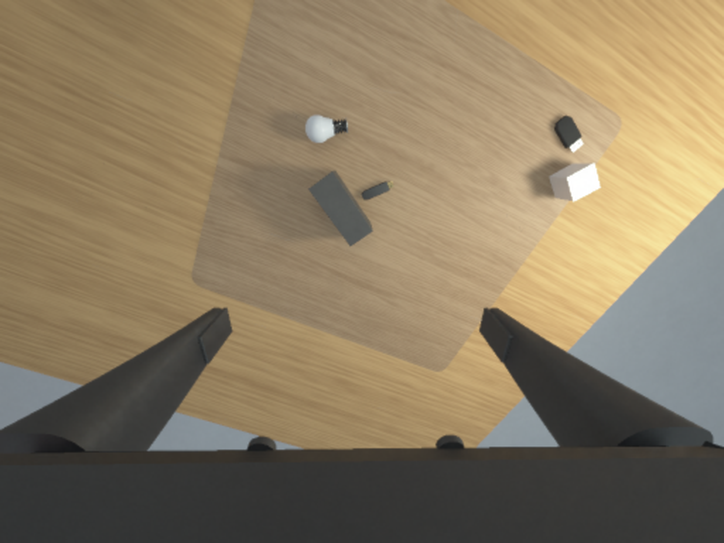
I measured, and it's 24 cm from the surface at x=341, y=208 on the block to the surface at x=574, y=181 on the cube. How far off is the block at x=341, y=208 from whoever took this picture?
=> around 25.9 cm
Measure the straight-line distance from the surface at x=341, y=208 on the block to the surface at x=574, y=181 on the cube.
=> 24 cm
